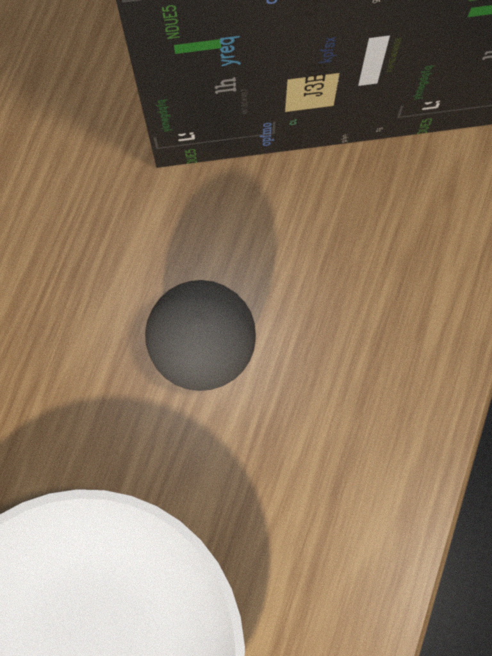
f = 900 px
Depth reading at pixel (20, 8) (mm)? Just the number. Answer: 381
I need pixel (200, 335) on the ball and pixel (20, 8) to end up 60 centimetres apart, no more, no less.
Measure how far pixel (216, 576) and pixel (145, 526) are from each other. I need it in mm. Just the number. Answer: 31
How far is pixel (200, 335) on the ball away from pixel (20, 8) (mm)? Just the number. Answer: 177
